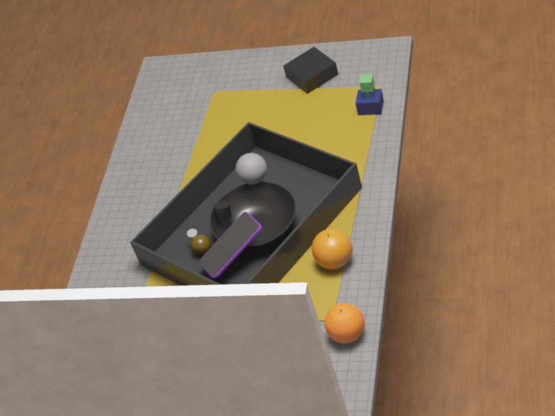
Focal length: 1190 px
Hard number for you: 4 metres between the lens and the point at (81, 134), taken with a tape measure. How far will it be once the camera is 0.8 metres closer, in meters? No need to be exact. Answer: It works out to 3.2 metres.
